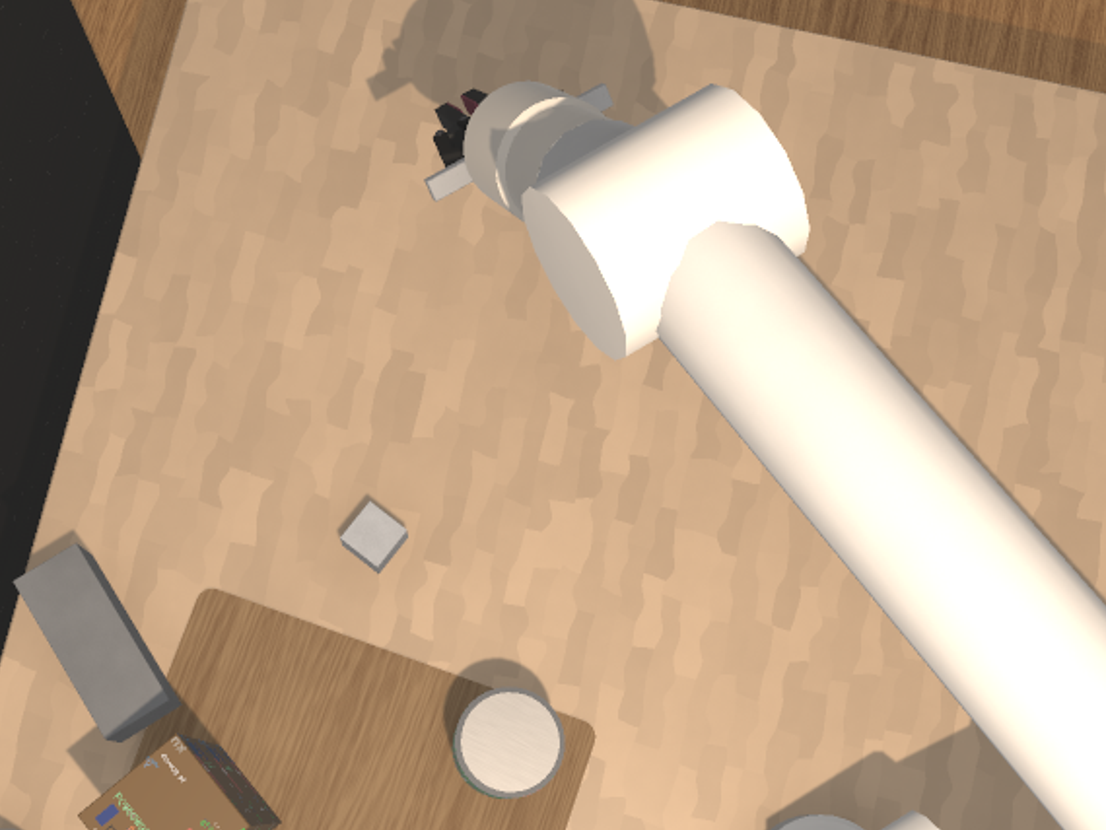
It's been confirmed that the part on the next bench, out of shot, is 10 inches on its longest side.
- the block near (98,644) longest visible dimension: 5.5 inches.
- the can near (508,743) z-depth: 40.3 inches.
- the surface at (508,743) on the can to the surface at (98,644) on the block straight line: 11.9 inches.
